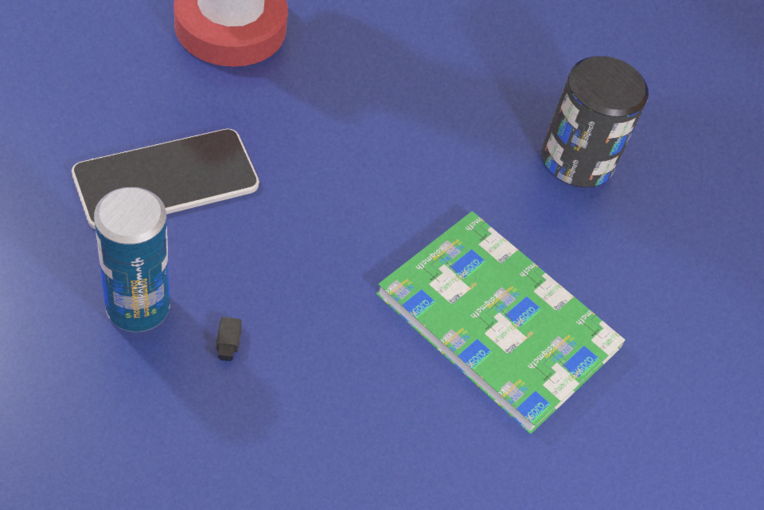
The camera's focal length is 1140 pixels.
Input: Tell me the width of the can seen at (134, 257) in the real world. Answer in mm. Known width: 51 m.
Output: It looks closer to 51 mm, so I'd double-check that 51 m.
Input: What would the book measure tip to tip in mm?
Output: 182 mm
